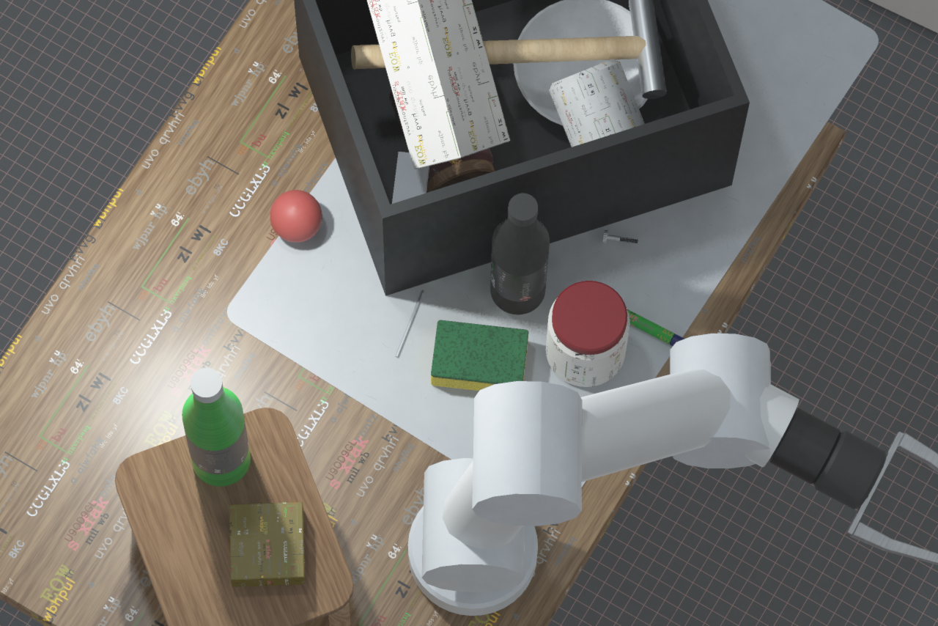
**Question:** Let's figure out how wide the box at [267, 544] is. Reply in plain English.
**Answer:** I'd put it at 0.07m.

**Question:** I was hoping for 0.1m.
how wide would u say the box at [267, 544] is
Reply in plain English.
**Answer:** 0.07m

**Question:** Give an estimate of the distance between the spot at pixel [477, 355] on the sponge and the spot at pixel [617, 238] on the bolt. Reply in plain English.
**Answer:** My estimate is 0.21m.

